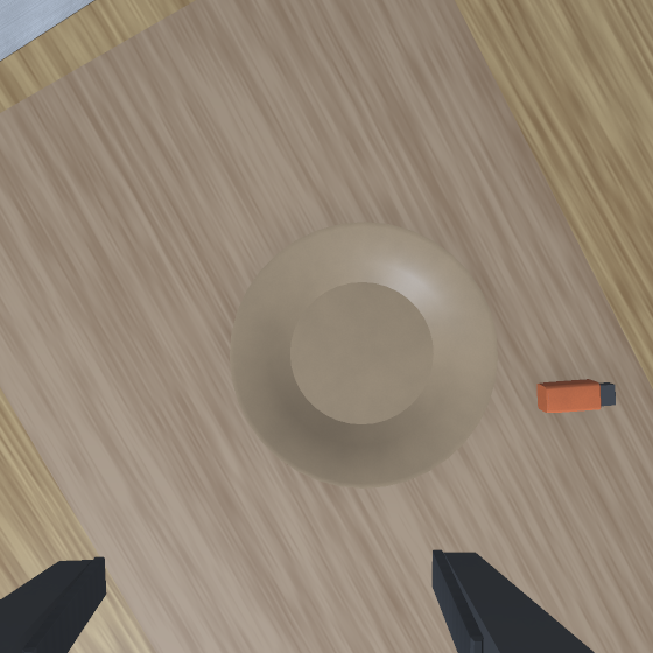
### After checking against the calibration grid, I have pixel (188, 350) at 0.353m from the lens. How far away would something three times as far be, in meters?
1.059

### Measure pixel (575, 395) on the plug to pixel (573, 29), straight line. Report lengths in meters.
0.238

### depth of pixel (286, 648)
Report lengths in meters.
0.367

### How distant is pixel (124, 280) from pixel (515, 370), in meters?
0.272

